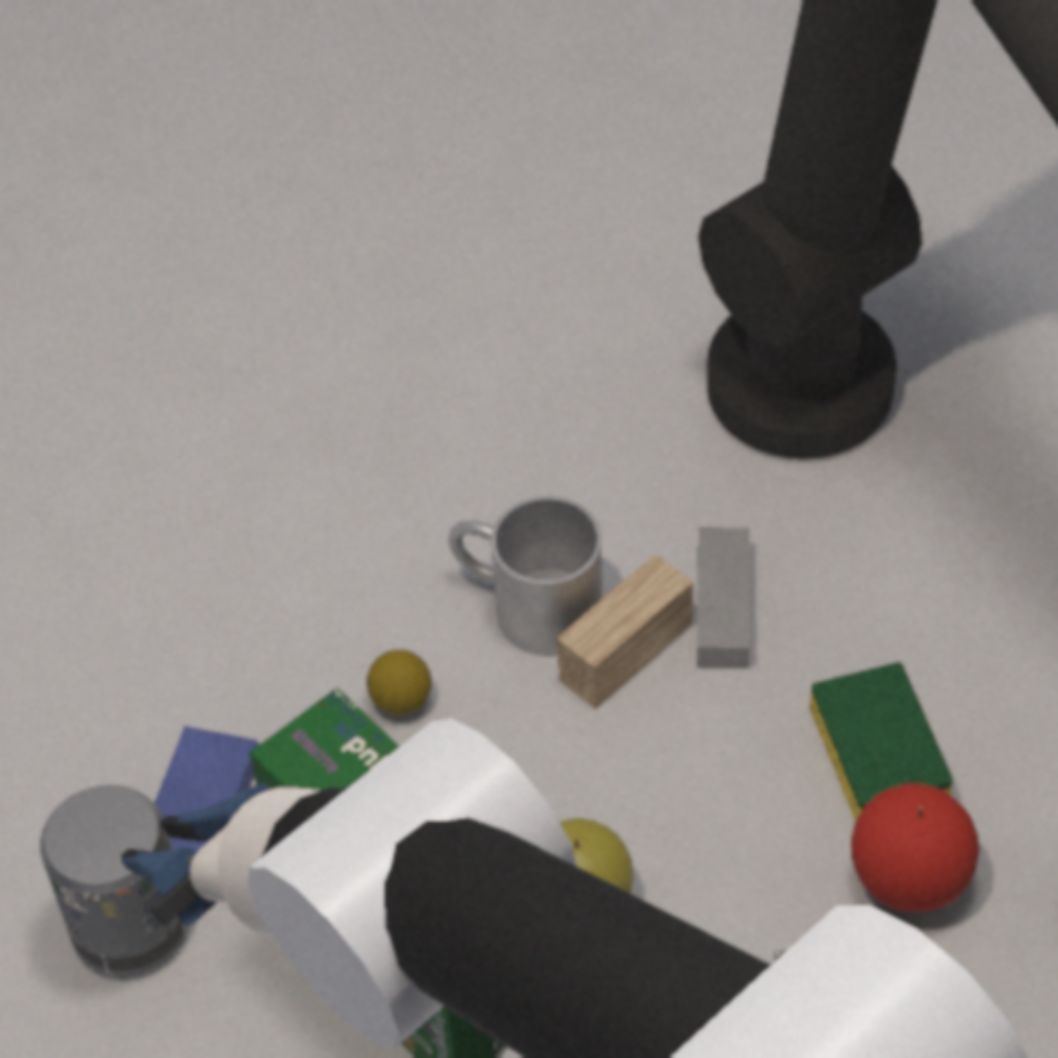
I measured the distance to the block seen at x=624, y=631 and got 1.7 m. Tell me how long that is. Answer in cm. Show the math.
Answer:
Distance from the camera = 170.0 cm (as stated)
Opposite edges: (563, 685), (686, 577)
Size in pixels = sqrt((686 - 563)^2 + (685 - 577)^2) = 164 px
Focal length ≈ 2610 px
Real size = distance from the camera * size in pixels / focal length = 170.0 * 164 / 2610 = 10.7 cm
